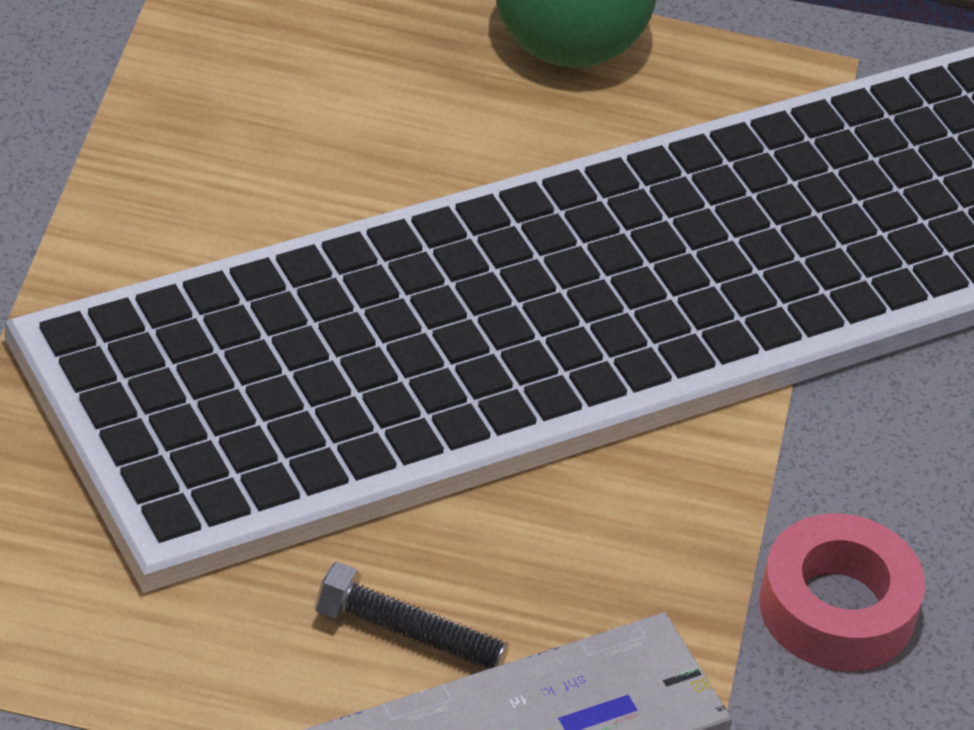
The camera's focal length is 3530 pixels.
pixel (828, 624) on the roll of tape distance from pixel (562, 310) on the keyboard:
0.17 metres.
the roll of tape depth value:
1.24 metres.
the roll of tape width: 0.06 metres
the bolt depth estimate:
1.31 metres.
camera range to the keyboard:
1.42 metres.
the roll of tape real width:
0.06 metres.
